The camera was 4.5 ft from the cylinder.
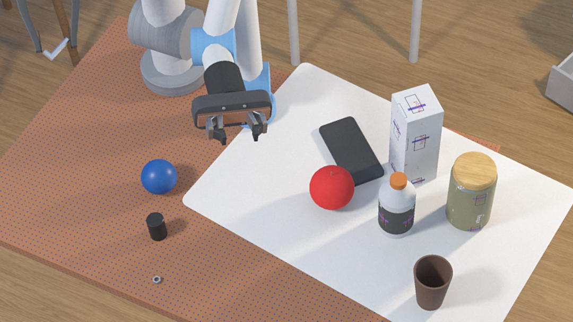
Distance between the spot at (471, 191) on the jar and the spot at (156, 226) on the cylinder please Around 1.4 ft.
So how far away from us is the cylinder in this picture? 4.5 ft.
